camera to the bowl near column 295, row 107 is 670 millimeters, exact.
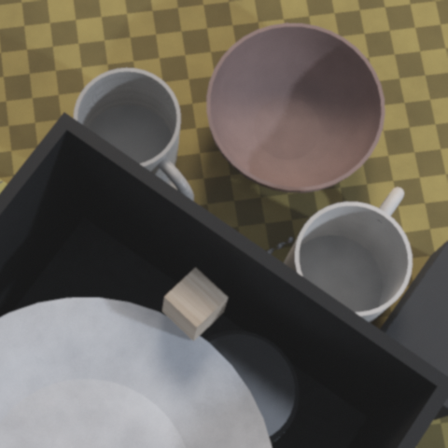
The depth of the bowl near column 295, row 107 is 670 millimeters.
